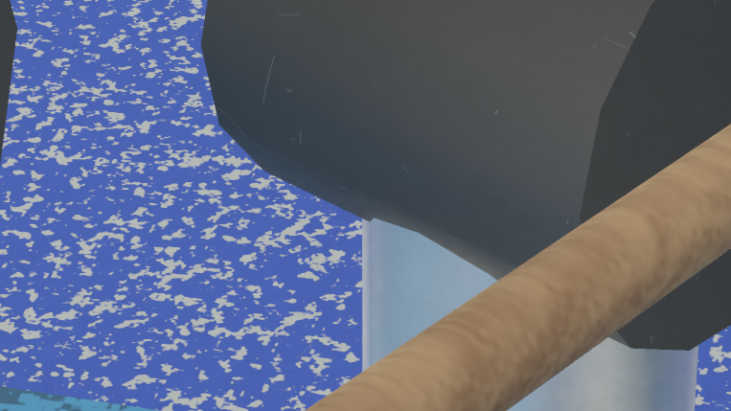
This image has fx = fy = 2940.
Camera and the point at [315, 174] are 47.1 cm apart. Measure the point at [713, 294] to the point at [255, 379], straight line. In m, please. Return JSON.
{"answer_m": 1.199}

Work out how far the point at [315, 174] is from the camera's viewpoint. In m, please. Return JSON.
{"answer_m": 0.471}

